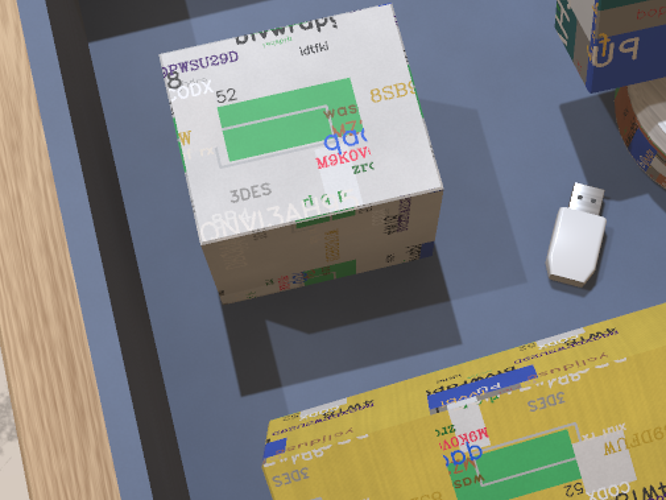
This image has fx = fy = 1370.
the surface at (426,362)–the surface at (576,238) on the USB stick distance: 7.5 centimeters.
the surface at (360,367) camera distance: 52.1 centimeters.
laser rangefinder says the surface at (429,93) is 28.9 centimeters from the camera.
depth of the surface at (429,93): 28.9 centimeters.
